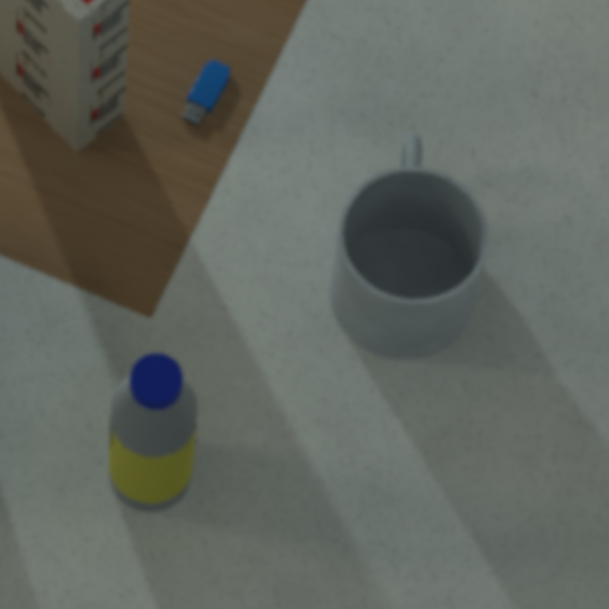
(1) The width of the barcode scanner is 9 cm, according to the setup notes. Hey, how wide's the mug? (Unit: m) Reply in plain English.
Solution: The physical width of the mug comes out to 0.11 metres.
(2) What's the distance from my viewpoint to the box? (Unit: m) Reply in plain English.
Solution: The box sits 2.7 metres from the camera.
